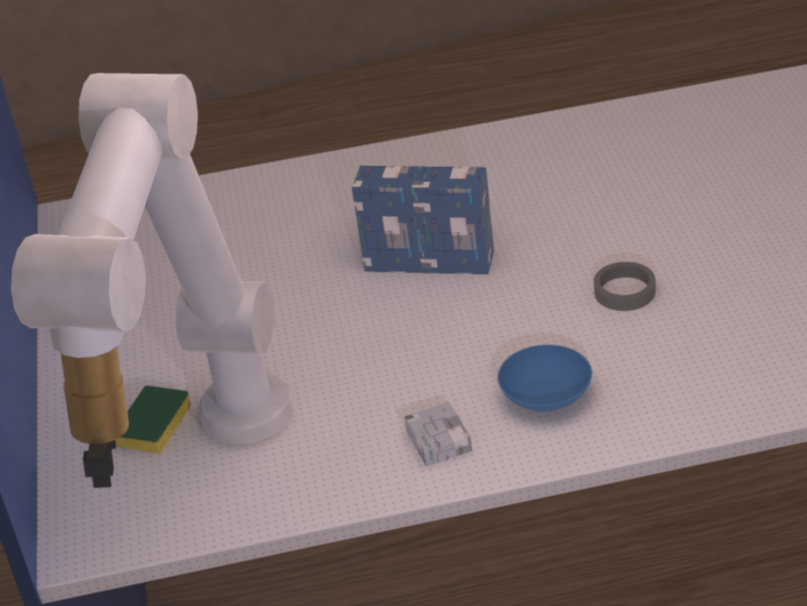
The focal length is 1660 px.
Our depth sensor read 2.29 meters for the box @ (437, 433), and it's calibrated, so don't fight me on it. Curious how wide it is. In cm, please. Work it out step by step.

Distance from the camera = 229.0 cm (as stated)
Opposite edges: (413, 441), (462, 425)
Apparent size = sqrt((462 - 413)**2 + (441 - 425)**2) = 52 px
True size = distance from the camera * apparent size / focal length = 229.0 * 52 / 1660 = 7.2 cm
